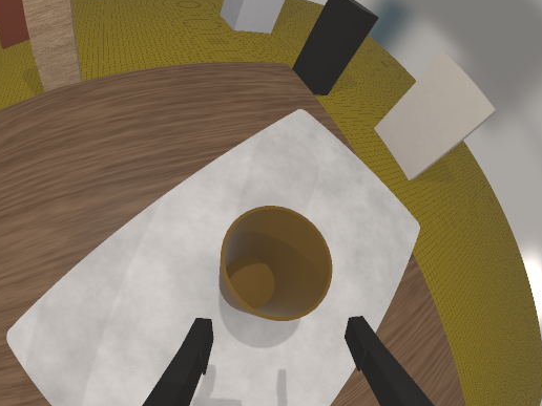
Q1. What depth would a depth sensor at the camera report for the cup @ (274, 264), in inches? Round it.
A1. 11

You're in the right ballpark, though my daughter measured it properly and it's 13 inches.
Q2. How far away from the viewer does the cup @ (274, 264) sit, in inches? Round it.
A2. 13

